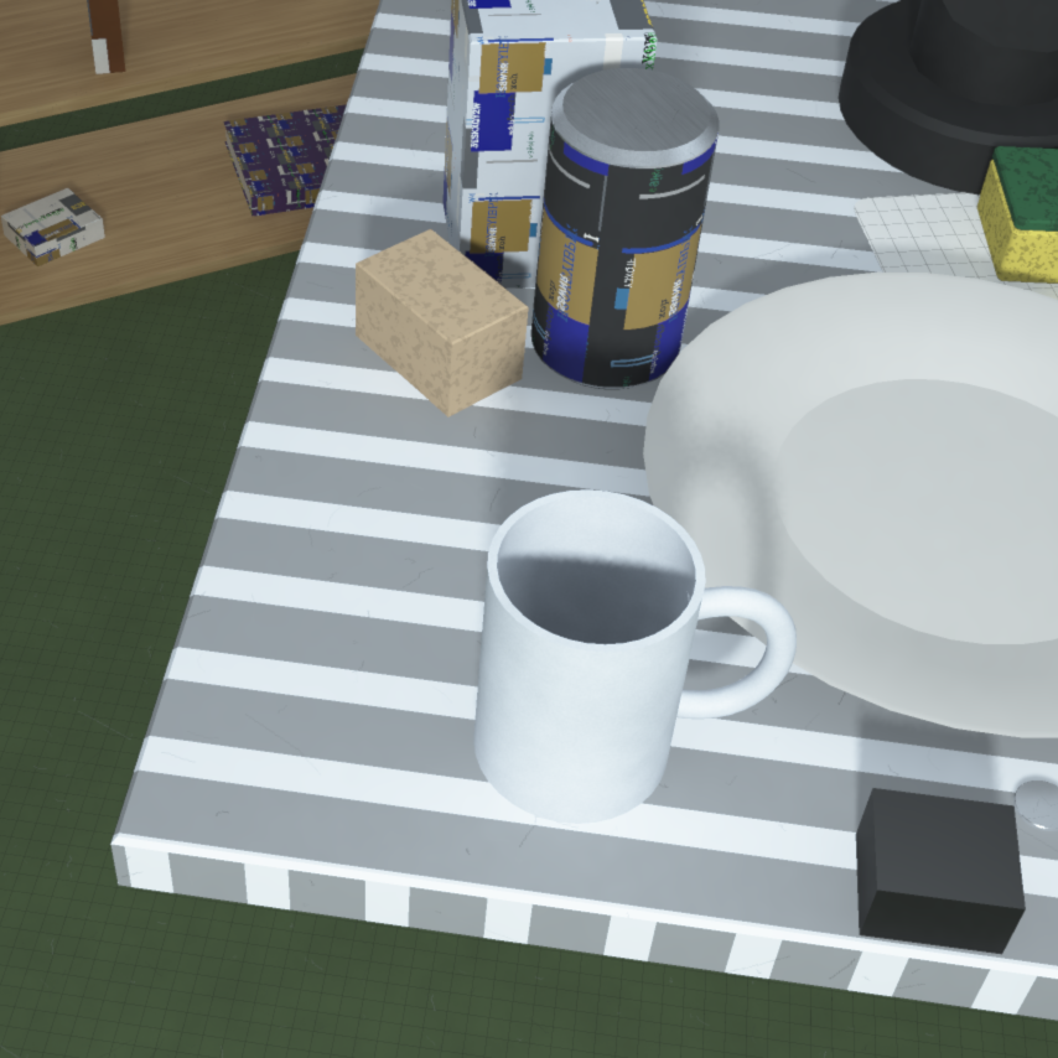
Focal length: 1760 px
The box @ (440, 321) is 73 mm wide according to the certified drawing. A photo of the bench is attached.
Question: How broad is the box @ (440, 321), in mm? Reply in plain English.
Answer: You said it's 73 mm.

